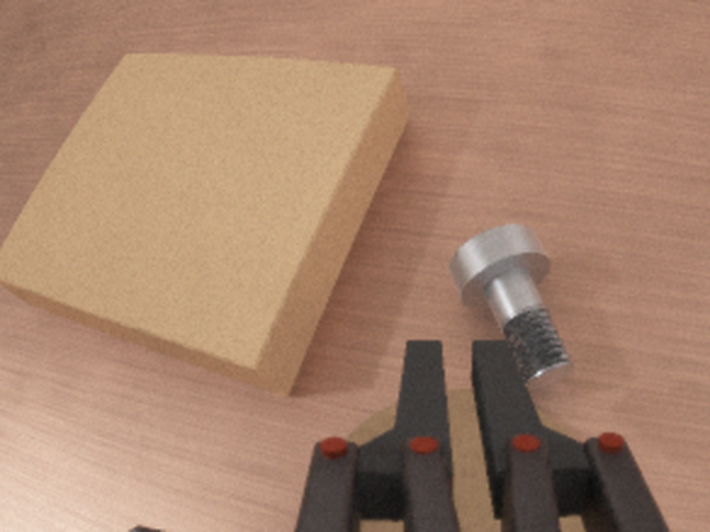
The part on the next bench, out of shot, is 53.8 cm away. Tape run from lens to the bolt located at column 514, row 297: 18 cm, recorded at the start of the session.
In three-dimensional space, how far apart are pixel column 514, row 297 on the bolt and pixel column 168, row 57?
19.2 cm.
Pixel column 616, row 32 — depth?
25.2 cm.
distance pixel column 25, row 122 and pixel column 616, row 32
31.5 cm.
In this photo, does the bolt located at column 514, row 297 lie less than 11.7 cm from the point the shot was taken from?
No.
